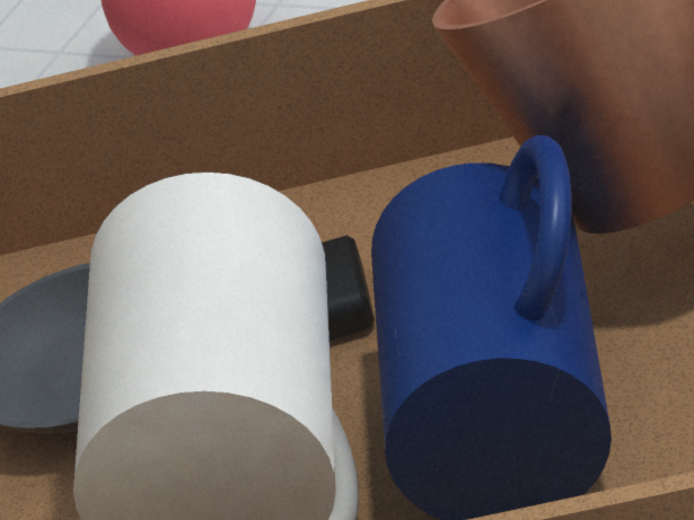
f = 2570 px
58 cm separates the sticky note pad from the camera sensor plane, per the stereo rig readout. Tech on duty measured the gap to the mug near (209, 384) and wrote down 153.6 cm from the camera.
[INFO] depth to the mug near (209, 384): 153.6 cm.
